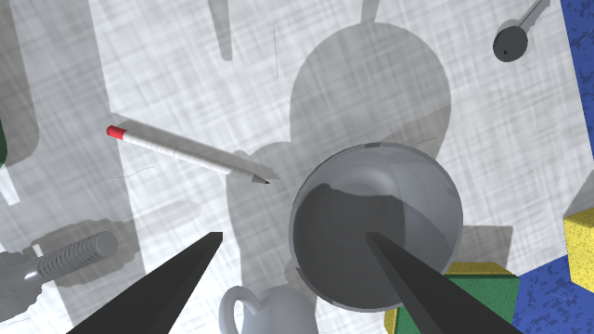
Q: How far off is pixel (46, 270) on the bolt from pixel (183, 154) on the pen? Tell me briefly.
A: Looks like 12 cm.
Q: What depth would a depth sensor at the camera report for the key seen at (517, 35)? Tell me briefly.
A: Approximately 20.2 cm.
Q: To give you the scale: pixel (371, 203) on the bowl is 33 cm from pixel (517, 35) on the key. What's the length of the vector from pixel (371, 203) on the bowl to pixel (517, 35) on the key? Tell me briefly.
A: 33 cm
